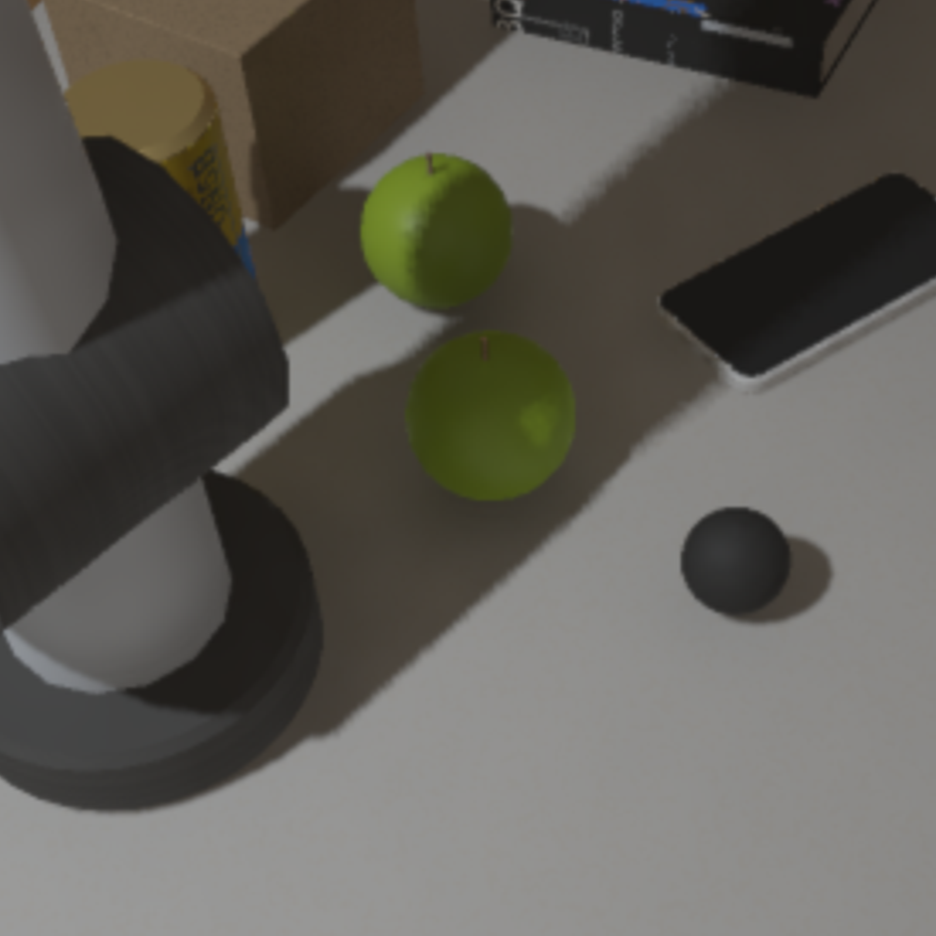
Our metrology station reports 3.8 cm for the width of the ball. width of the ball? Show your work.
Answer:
Real size ≈ 3.8 cm (your figure)
Answer: 3.8 cm
